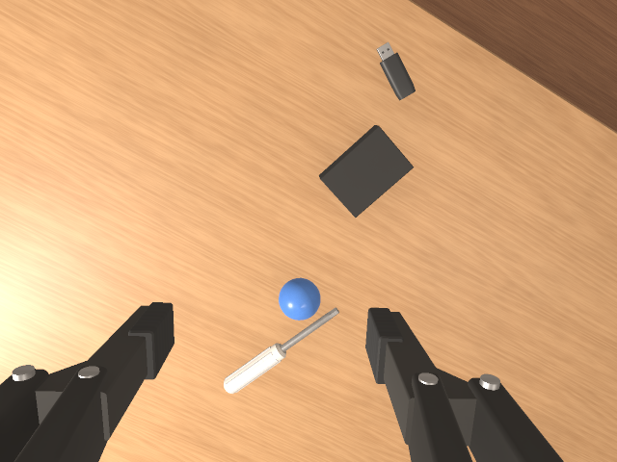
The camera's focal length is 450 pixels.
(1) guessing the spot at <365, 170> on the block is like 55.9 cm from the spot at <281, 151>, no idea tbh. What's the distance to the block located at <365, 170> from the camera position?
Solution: 42.5 cm.
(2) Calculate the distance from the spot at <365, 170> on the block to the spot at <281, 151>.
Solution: 8.6 cm.
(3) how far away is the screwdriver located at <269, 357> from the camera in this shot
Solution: 48.2 cm.
